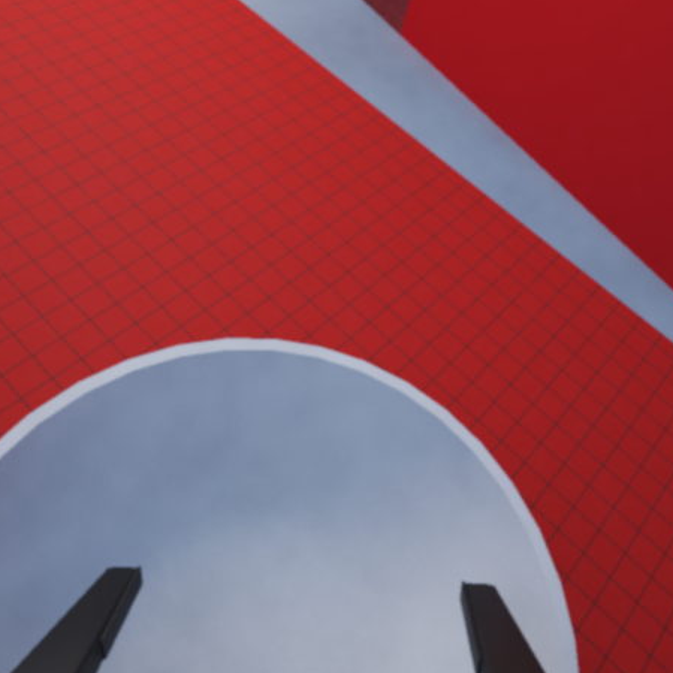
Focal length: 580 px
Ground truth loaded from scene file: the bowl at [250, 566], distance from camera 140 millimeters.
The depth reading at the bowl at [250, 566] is 140 millimeters.
